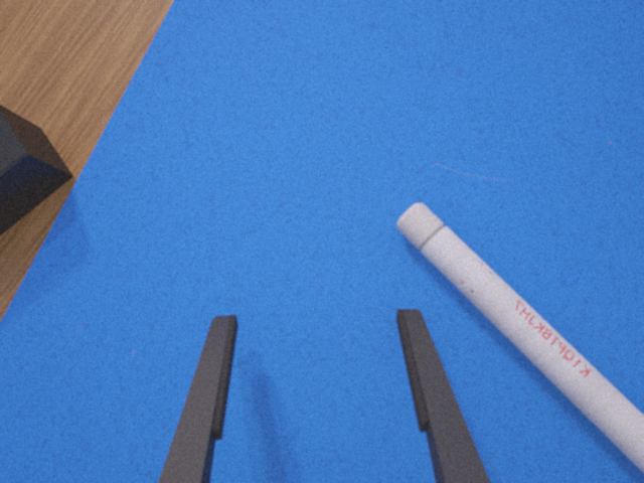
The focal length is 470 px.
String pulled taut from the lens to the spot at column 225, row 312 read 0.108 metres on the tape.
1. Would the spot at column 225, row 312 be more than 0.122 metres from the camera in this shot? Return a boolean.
False
